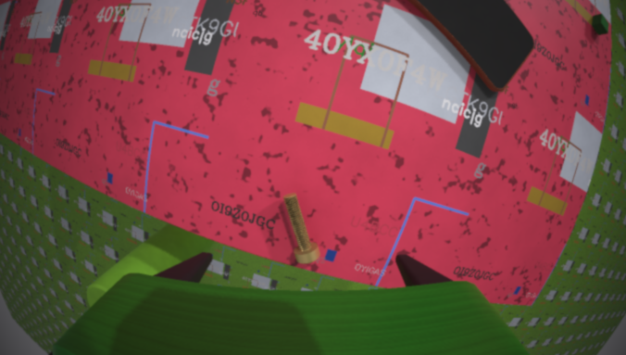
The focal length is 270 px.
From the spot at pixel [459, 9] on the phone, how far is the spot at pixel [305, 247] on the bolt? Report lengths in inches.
About 8.6 inches.
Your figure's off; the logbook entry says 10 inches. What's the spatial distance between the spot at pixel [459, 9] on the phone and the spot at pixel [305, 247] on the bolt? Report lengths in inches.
No need to estimate: it's 10 inches.
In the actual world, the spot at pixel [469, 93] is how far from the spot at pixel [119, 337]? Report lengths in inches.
It comes to 10.9 inches.
